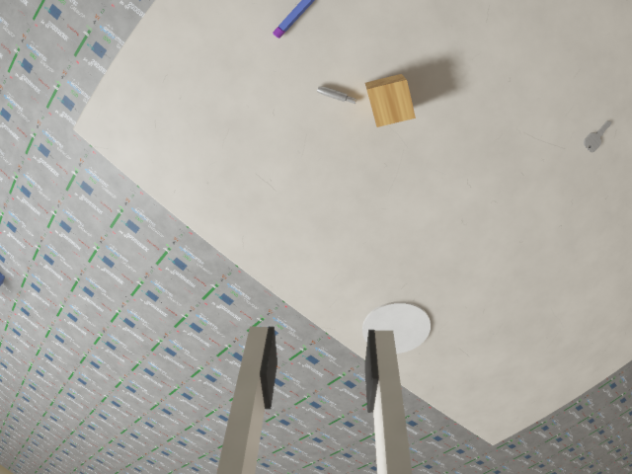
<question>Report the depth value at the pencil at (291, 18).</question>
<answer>About 0.358 m</answer>
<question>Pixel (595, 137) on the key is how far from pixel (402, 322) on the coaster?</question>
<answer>About 0.333 m</answer>
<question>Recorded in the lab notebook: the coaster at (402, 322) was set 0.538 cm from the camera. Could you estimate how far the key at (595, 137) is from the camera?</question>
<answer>About 0.393 m</answer>
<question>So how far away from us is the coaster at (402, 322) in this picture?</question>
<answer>I think there's been a mix-up: it looks like 0.538 m, not 0.538 cm.</answer>
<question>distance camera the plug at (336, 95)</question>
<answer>About 0.394 m</answer>
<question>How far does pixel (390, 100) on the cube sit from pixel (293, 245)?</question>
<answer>About 0.207 m</answer>
